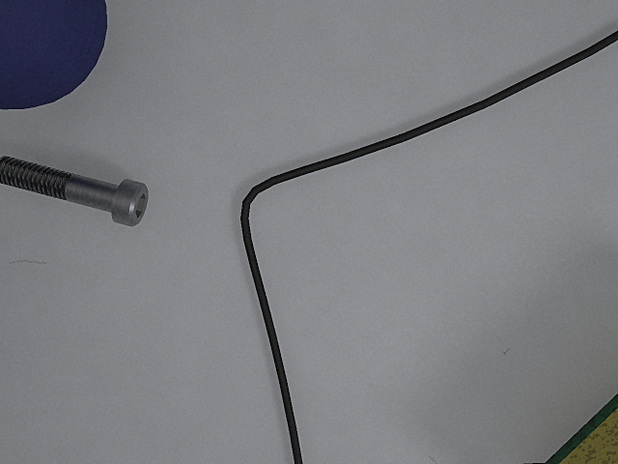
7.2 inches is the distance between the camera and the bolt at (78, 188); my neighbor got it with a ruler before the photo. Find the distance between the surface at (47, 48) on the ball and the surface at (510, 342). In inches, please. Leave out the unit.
6.9
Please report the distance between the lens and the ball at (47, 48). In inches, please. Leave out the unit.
5.9
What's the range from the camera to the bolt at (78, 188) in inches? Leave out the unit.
7.2
